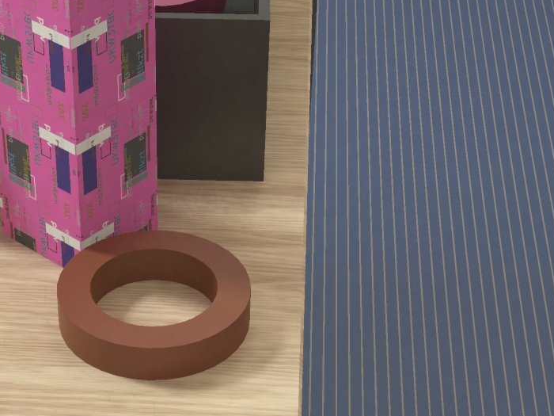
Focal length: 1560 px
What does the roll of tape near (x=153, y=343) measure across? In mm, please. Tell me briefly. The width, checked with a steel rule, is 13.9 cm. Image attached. Based on your figure, 139 mm.
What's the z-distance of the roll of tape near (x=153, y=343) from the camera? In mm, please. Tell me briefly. 1097 mm from the camera.
